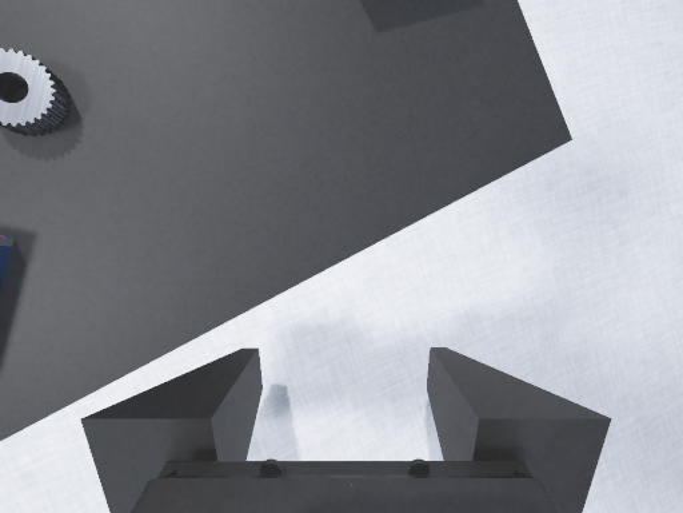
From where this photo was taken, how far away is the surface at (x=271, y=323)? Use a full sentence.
The surface at (x=271, y=323) is at a depth of 15.7 cm.
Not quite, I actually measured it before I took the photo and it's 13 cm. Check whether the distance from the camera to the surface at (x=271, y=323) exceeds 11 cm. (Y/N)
Y
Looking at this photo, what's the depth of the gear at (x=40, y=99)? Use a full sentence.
Measured from the camera, the gear at (x=40, y=99) is 10.4 cm away.
